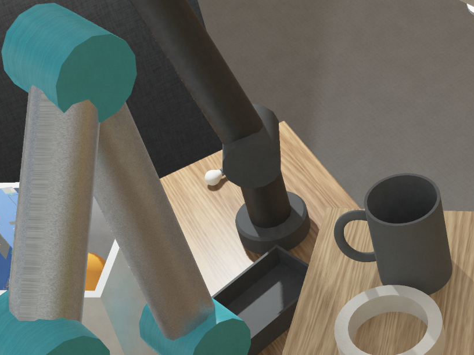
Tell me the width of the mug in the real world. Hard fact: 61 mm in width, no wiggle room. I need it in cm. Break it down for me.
Real size = 6.1 cm (your figure)
No estimate is needed, so the answer is 6.1 cm.
